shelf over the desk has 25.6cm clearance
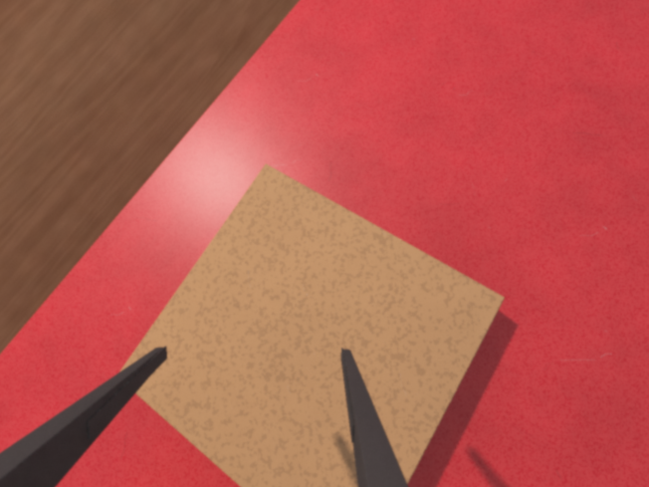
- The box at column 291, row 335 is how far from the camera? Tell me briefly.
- Seen from the camera, the box at column 291, row 335 lies at a depth of 21.1cm.
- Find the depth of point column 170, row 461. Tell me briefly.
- Point column 170, row 461 is at a depth of 23.5cm.
